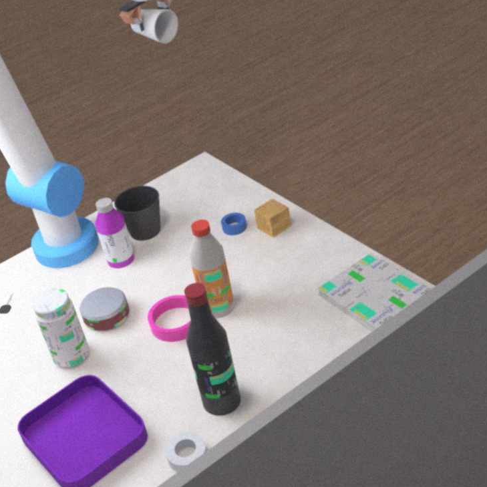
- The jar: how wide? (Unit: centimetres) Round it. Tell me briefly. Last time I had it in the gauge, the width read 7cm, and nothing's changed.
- 7cm
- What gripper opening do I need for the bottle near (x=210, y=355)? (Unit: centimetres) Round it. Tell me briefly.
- 6cm
